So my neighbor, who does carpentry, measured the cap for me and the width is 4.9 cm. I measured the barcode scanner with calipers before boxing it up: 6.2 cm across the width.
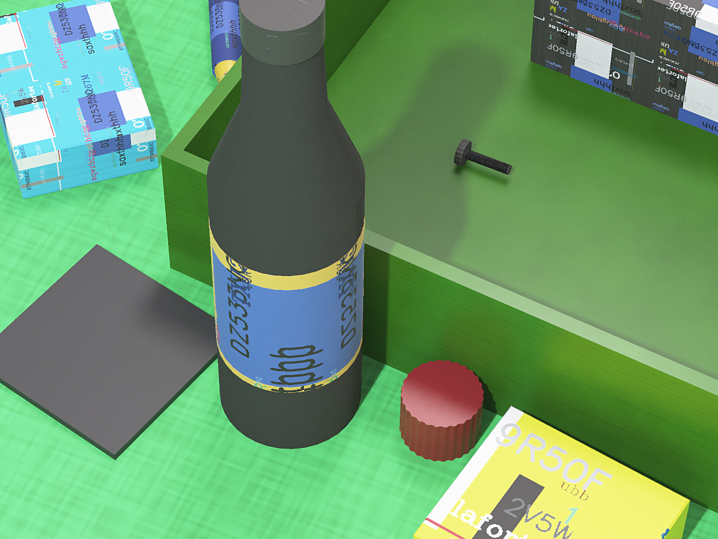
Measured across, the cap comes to 4.9 cm.
